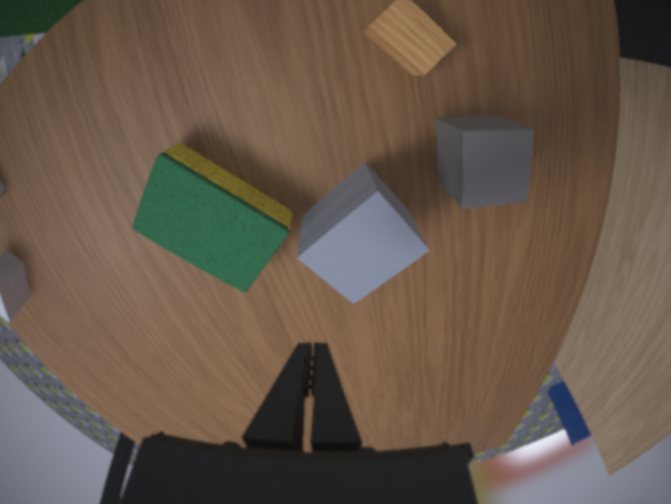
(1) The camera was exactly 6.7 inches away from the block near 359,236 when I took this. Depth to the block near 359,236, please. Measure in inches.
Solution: 6.7 inches
